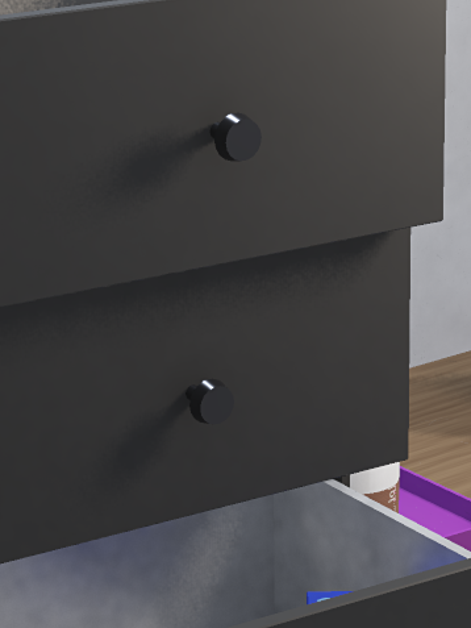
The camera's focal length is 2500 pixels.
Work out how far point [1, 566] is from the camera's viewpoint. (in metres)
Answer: 1.65 metres
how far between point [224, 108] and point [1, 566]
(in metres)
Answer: 0.38 metres
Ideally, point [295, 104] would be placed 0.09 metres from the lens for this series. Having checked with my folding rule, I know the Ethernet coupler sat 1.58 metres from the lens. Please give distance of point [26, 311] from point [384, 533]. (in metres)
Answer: 0.33 metres
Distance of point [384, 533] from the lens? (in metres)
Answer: 1.65 metres
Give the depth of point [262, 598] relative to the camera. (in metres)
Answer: 1.78 metres
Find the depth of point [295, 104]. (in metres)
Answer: 1.47 metres
